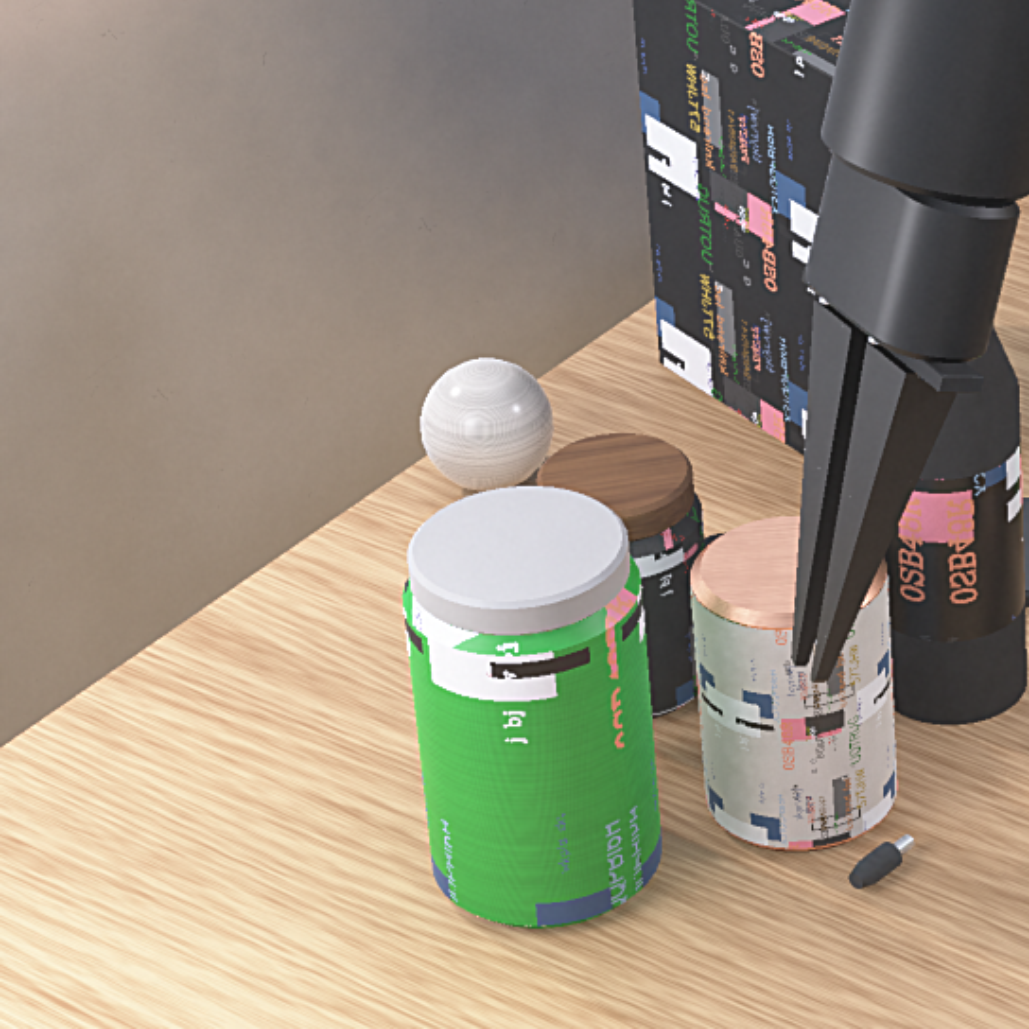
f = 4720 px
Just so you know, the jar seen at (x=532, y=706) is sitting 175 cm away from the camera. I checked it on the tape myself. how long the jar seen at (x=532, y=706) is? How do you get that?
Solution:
Distance from the camera ≈ 175.0 cm (your figure)
Edges: (510, 489), (558, 925)
Size in the image = sqrt((558 - 510)^2 + (925 - 489)^2) = 439 px
True size = distance from the camera * size in the image / focal length = 175.0 * 439 / 4720 = 16.3 cm
